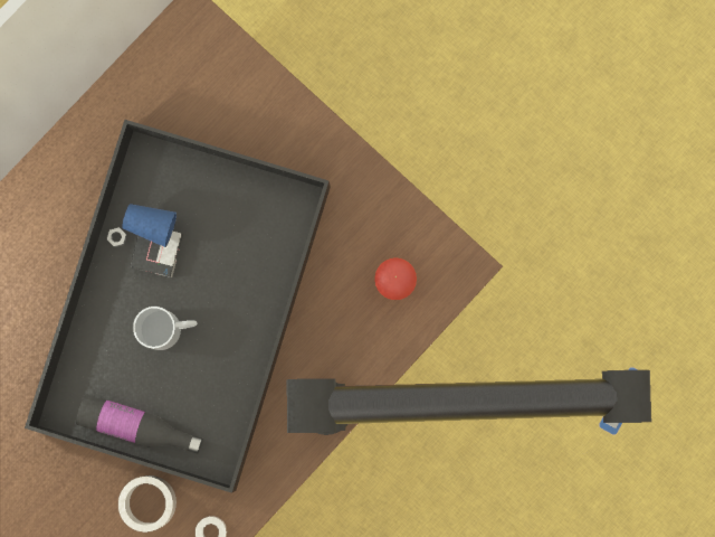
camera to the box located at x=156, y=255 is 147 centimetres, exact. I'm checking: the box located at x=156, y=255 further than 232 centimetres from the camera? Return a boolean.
false
